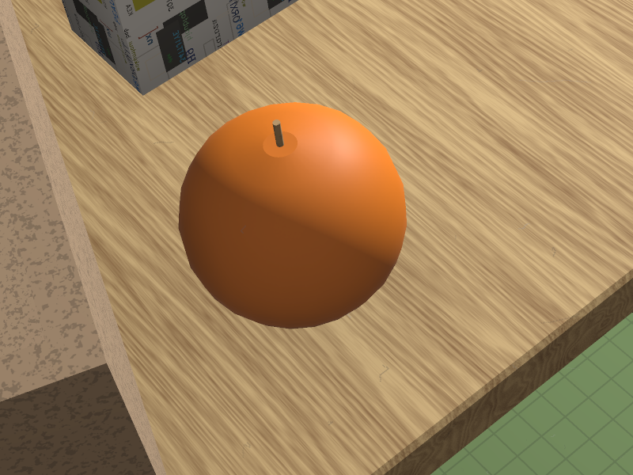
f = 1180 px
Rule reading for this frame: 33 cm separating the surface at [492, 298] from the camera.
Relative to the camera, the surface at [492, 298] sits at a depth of 33 cm.
